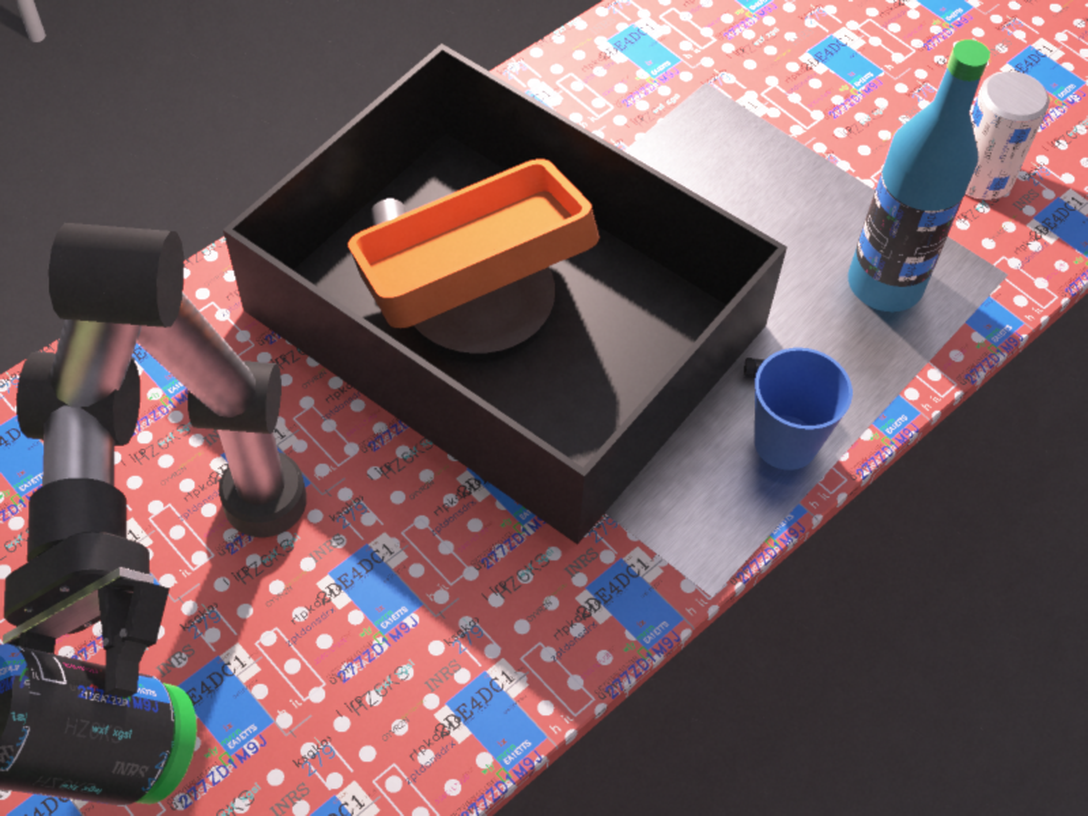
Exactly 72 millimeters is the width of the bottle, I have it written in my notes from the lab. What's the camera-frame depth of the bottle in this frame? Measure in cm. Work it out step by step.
True size ≈ 7.2 cm (from the question)
Opposite edges: (886, 161), (966, 188)
Size in pixels = √((966 − 886)² + (188 − 161)²) = 84 px
Focal length ≈ 1440 px
Distance from the camera = focal length × true size / size in pixels = 1440 × 7.2 / 84 = 123.4 cm
